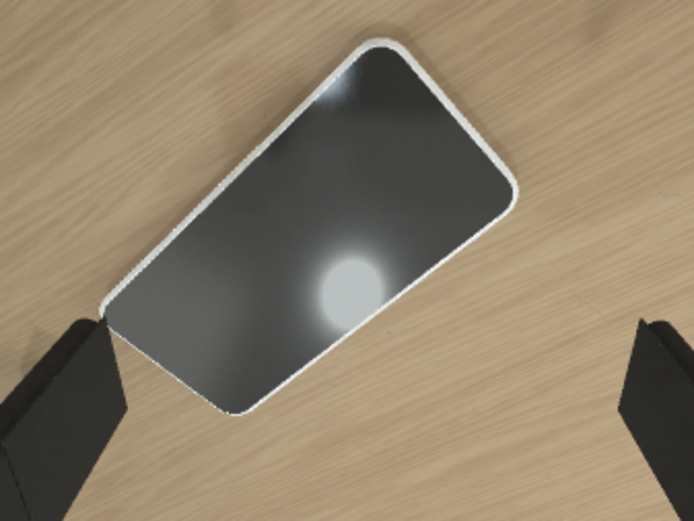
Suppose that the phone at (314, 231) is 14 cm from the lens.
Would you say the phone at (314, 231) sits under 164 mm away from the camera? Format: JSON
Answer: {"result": true}
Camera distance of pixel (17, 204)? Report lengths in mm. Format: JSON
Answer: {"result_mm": 149}
